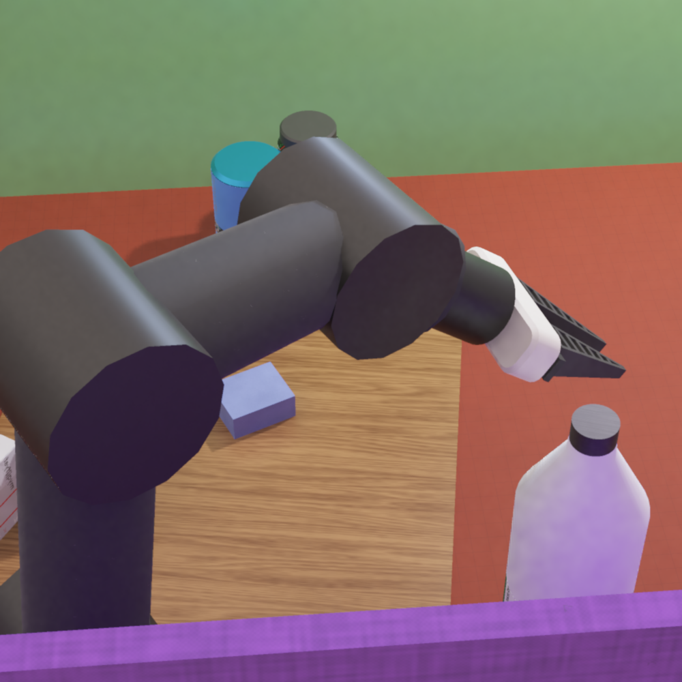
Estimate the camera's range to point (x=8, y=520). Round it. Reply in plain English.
Estimated at 49 inches.
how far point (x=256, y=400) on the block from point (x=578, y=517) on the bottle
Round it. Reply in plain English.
About 18 inches apart.
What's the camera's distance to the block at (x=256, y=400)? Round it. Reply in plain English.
52 inches or so.
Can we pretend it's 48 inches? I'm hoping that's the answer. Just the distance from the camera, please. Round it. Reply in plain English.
The camera is 52 inches from the block at (x=256, y=400).
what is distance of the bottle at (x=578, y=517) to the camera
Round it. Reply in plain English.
Its depth is about 37 inches.
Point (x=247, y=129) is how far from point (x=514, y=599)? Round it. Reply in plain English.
It comes to 34 inches.
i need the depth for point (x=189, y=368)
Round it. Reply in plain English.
Around 30 inches.
